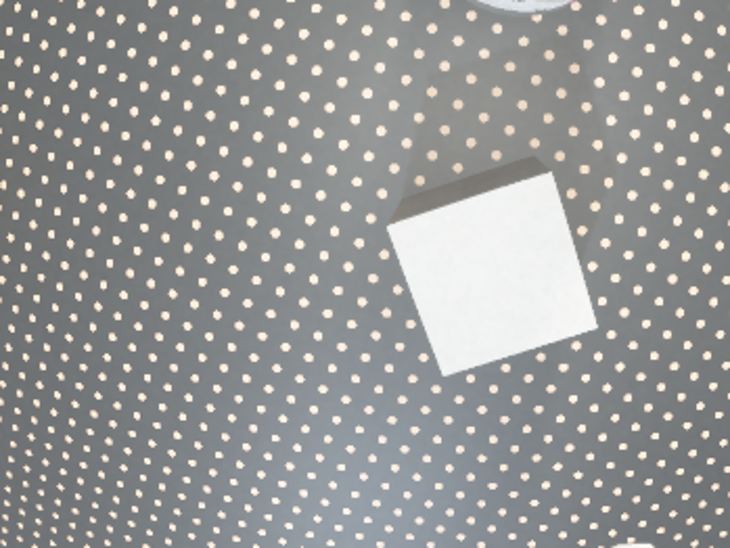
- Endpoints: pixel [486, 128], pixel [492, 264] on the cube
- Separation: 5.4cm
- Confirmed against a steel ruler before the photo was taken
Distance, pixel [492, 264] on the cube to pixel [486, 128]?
5.4cm
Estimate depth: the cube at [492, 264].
approximately 17.2cm
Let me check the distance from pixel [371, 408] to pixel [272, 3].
approximately 13.9cm
